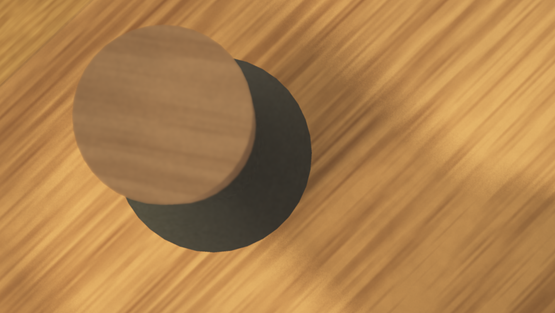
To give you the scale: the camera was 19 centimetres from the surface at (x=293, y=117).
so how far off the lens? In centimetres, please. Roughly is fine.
19
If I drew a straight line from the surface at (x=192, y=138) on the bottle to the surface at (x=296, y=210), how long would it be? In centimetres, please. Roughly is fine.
23
